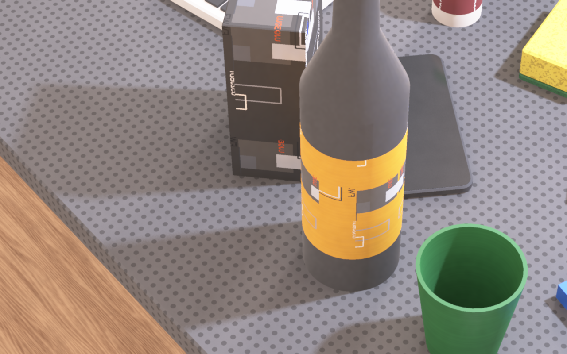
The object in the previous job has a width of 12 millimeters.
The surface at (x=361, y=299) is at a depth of 1107 millimeters.
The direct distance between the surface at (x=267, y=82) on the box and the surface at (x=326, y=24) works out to 222 millimeters.
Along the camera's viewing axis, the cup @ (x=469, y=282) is 1073 millimeters out.
